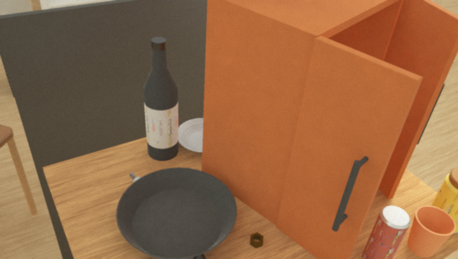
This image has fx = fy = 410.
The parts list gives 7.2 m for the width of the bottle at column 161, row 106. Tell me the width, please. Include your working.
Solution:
7.2 m can't be right, so I'll go by the picture.
Depth ≈ 91.0 cm
Edge pixels: (144, 99), (177, 98)
Span in pixels = sqrt((177 - 144)^2 + (99 - 98)^2) = 33 px
Physical span = depth * span in pixels / focal length = 91.0 * 33 / 410 = 7.3 cm
